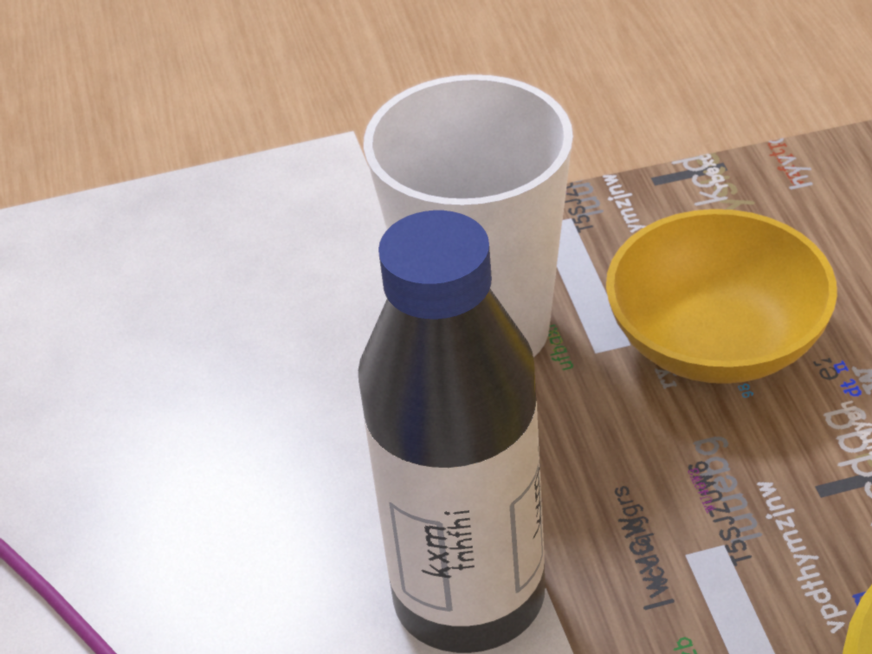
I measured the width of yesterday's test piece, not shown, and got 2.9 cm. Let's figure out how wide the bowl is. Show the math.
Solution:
Distance ≈ 63.4 cm
Endpoints: (606, 290), (835, 302)
Size in pixels = √((835 - 606)² + (302 - 290)²) = 229 px
Focal length ≈ 1710 px
Actual size = distance × size in pixels / focal length = 63.4 × 229 / 1710 = 8.5 cm
